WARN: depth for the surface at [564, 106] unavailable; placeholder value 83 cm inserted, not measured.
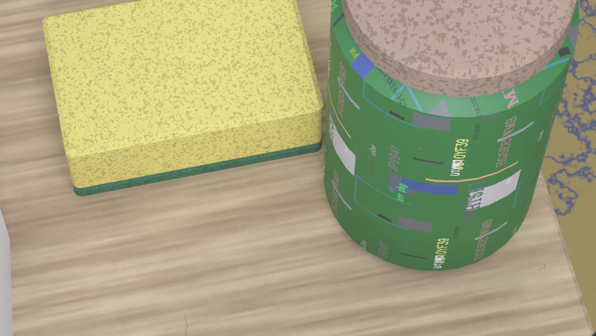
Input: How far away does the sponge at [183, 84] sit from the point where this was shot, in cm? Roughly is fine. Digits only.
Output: 65
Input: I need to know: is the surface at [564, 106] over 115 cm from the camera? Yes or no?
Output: yes
